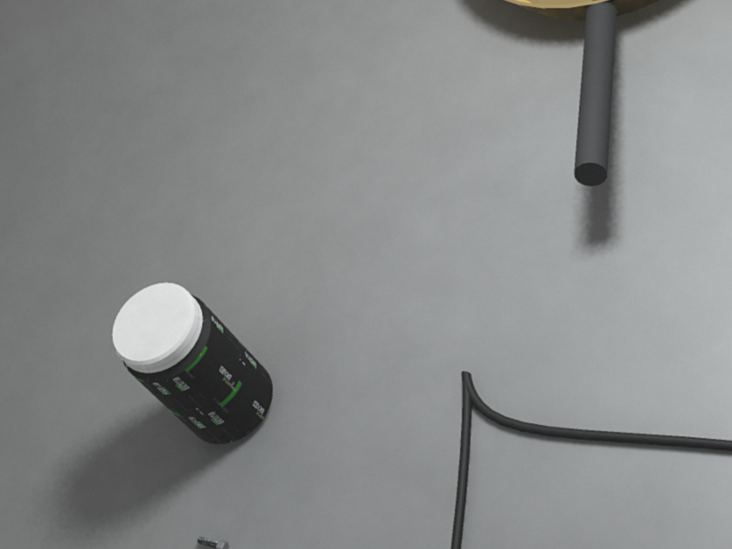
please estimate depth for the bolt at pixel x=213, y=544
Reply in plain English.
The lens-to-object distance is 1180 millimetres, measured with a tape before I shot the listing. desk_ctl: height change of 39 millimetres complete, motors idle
From what you told me, 1180 millimetres.

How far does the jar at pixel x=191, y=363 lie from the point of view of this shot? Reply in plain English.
The depth is 1144 millimetres.

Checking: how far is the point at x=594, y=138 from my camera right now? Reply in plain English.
The depth is 1148 millimetres.

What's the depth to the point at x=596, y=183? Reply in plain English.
1145 millimetres.

